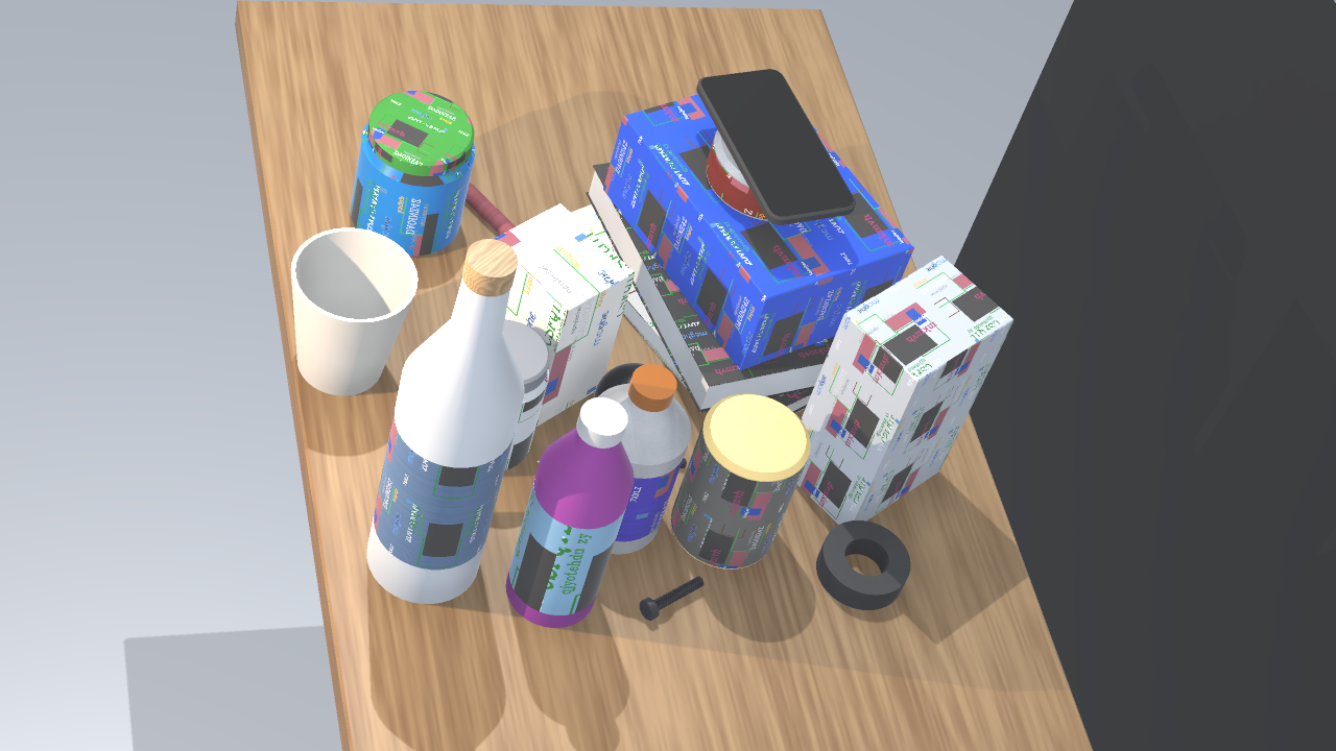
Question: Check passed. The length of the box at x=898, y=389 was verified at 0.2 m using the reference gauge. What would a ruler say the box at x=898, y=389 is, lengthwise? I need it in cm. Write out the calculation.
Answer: True size ≈ 20.0 cm (your figure)
Answer: 20.0 cm
